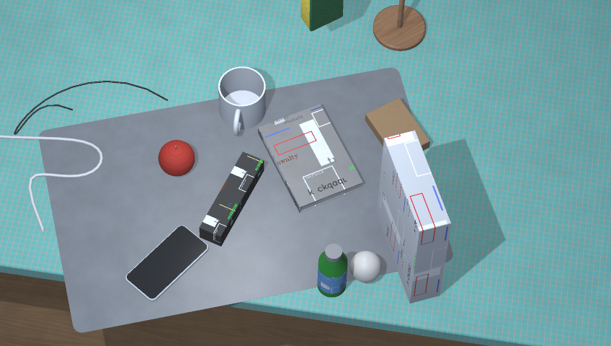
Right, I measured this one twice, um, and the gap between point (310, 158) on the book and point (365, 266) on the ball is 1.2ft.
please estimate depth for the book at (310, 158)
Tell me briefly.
16.6ft from the camera.
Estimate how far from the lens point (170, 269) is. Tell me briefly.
16.1ft from the camera.
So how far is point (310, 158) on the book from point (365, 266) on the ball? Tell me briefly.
1.2ft, as you mentioned.
